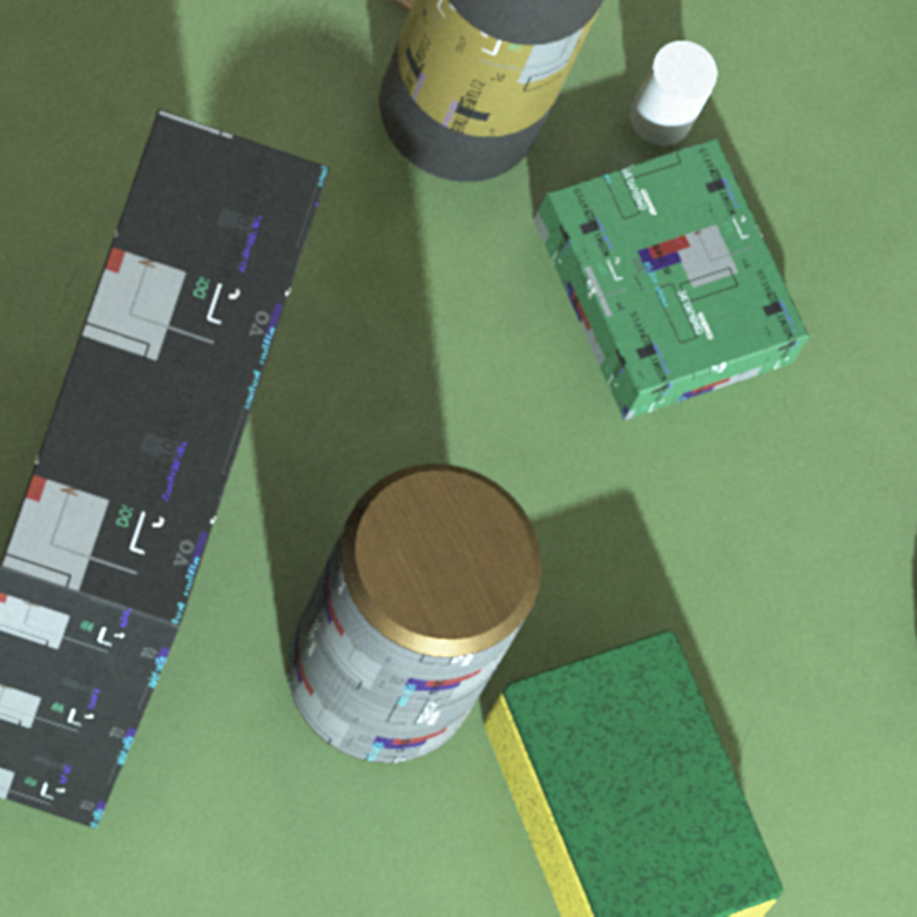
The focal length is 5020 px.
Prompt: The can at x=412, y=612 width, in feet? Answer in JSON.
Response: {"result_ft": 0.2}

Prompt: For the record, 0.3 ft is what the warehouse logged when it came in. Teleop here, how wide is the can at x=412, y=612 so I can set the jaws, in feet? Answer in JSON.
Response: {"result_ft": 0.3}

